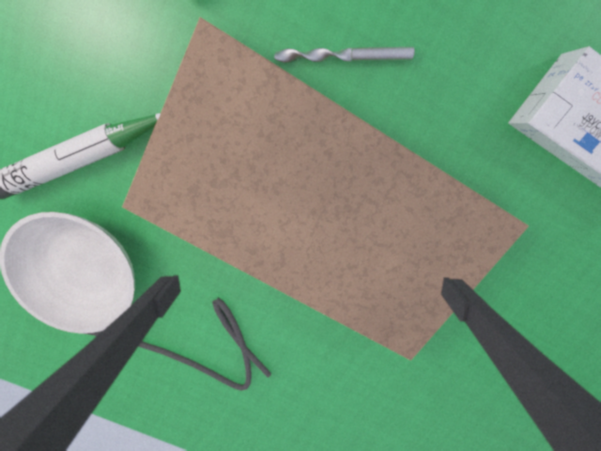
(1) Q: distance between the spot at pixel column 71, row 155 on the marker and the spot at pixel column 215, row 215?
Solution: approximately 10.4cm
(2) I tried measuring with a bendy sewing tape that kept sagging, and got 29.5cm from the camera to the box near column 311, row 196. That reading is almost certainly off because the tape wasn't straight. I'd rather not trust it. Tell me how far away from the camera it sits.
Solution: approximately 19.5cm
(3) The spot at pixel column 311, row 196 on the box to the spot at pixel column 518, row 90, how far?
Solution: approximately 15cm
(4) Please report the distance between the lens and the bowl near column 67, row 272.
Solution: approximately 25cm
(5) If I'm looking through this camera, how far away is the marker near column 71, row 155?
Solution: approximately 20.6cm
